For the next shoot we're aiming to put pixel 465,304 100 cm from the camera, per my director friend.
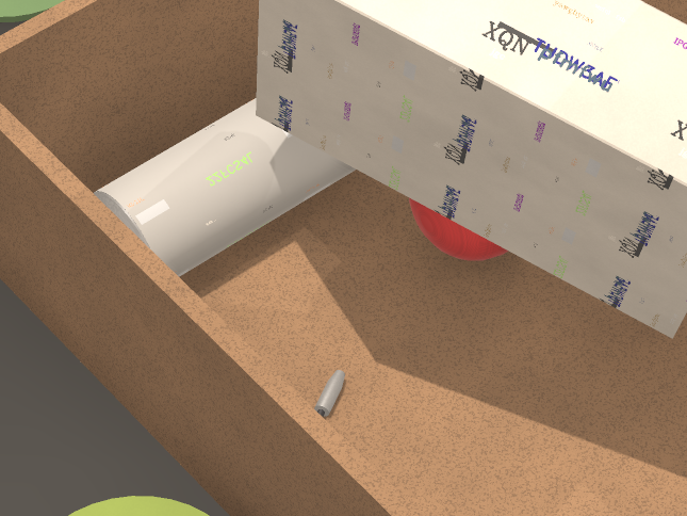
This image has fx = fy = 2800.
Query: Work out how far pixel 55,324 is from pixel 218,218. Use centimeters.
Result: Approx. 8.9 cm
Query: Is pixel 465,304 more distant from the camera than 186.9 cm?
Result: No
